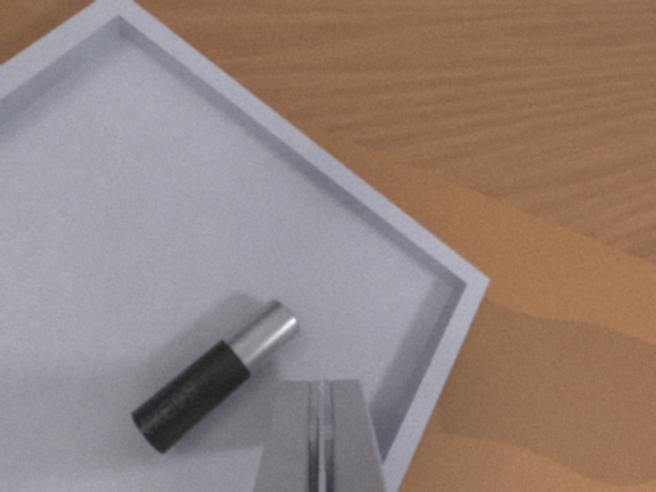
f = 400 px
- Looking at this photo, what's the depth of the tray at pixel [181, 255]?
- around 13 centimeters
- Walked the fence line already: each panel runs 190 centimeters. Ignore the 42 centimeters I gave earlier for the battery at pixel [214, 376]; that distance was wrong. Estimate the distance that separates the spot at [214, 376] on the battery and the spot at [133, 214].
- around 5.9 centimeters
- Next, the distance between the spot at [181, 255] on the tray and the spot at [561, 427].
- around 16.4 centimeters
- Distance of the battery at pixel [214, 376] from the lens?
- around 11.1 centimeters
